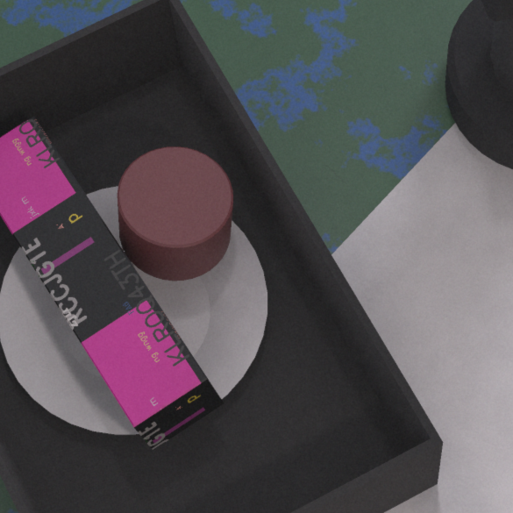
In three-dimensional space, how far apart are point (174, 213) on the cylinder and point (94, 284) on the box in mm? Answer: Approx. 57 mm.
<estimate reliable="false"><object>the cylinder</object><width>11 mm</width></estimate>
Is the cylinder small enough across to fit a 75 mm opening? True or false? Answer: True.
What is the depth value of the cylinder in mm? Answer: Approx. 835 mm.
